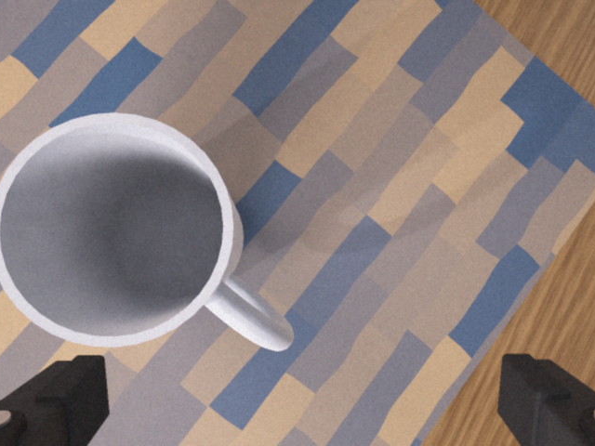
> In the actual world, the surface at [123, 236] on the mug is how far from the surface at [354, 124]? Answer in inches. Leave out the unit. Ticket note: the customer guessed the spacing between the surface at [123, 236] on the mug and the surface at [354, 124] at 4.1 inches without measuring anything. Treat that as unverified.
5.5
